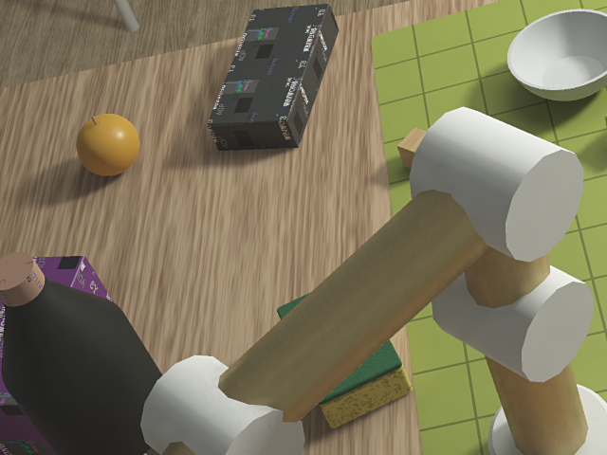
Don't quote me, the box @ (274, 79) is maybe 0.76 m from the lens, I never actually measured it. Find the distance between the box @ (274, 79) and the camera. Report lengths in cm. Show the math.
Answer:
Actual span ~ 9.1 cm
Endpoints: (232, 62), (317, 92)
Span in the image = sqrt((317 - 232)**2 + (92 - 62)**2) = 90 px
Focal length ~ 1390 px
Distance = focal length * actual span / span in the image = 1390 * 9.1 / 90 = 140.5 cm
